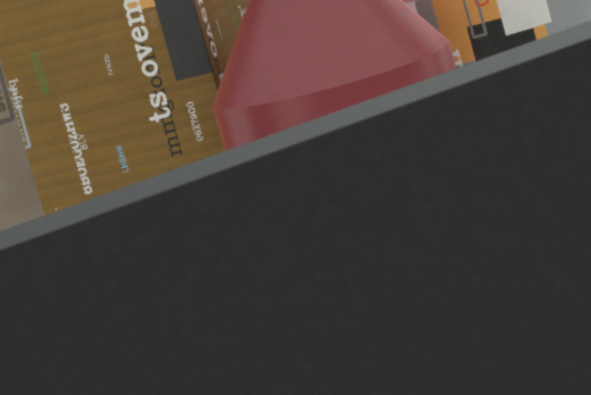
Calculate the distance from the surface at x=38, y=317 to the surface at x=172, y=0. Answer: about 51 cm
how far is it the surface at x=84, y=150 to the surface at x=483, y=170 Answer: about 48.1 cm
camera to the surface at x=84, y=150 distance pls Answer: about 136 cm
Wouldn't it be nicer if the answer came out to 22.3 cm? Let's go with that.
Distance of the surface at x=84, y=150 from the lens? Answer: about 136 cm
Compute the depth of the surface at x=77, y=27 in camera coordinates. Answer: about 135.4 cm
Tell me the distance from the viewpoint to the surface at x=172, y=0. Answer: about 134.7 cm
